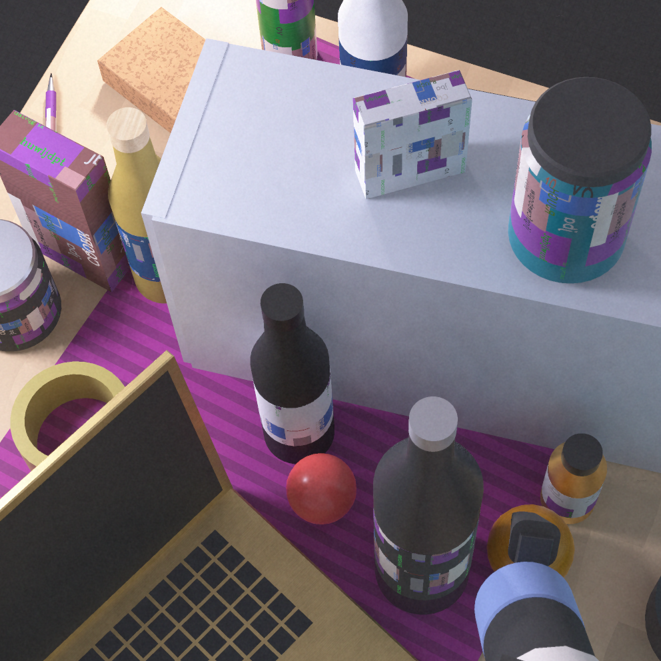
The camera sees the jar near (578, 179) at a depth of 87.8 cm.
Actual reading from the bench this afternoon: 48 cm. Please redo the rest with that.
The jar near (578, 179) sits 48 cm from the camera.
